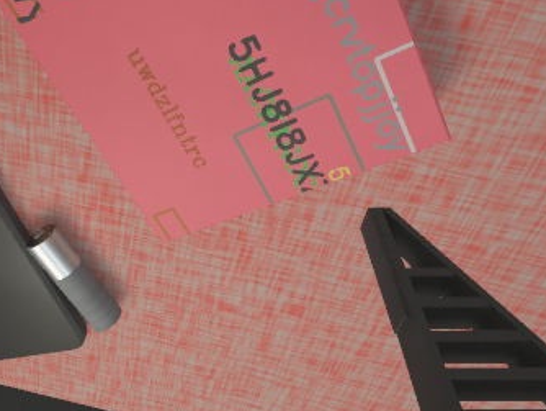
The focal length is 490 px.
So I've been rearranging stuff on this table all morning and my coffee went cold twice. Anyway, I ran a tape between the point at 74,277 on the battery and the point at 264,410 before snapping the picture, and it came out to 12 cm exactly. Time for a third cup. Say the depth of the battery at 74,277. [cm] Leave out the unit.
18.8
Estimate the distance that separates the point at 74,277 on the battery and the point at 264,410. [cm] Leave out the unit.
12
